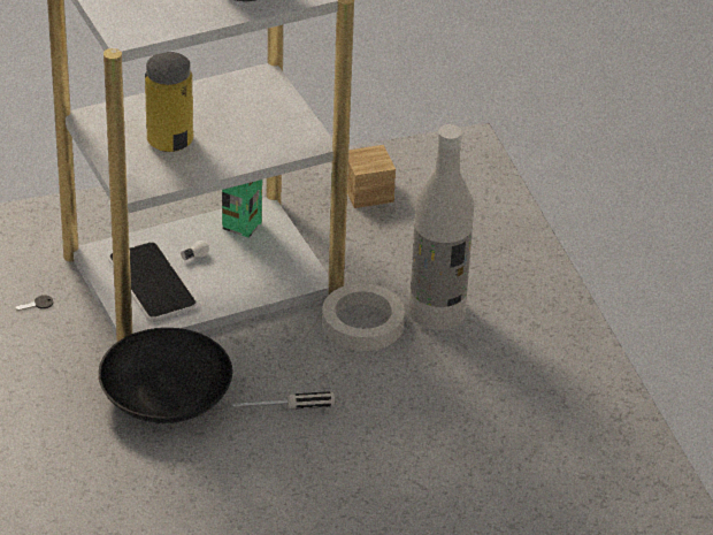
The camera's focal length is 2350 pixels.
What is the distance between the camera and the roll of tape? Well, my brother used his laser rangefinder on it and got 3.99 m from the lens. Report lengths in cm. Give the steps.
Depth = 399.0 cm (given)
Answer: 399.0 cm
